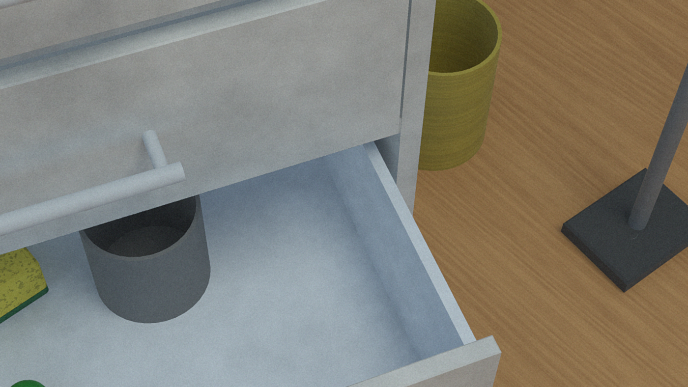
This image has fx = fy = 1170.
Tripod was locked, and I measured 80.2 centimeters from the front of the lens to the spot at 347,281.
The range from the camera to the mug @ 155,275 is 73.4 centimeters.
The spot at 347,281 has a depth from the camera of 80.2 centimeters.
